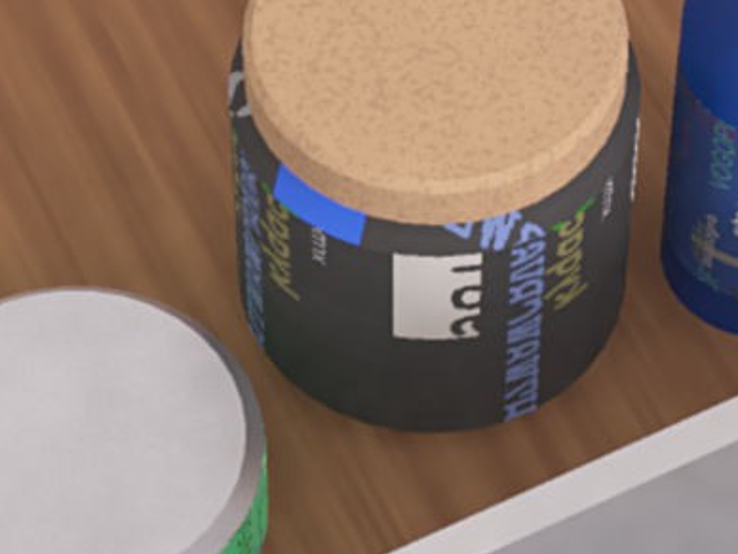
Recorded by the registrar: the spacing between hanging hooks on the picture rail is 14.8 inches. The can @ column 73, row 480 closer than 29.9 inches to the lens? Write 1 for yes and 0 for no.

0

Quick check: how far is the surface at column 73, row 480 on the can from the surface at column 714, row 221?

6.1 inches

